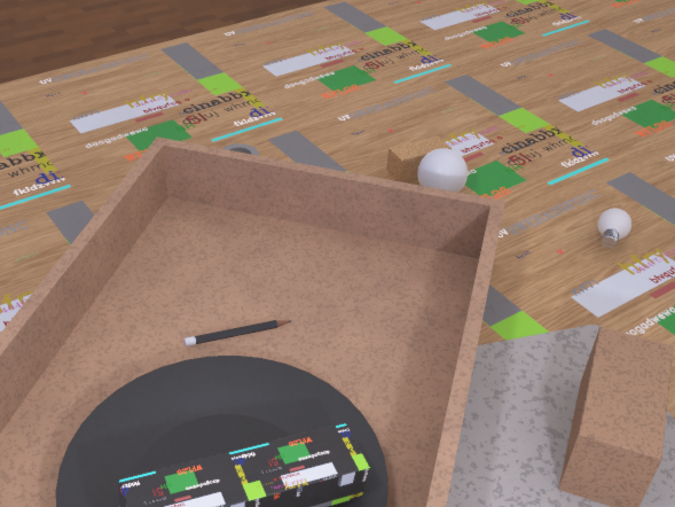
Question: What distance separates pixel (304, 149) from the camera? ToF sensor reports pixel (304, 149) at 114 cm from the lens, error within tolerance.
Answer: The camera is 114 cm from pixel (304, 149).

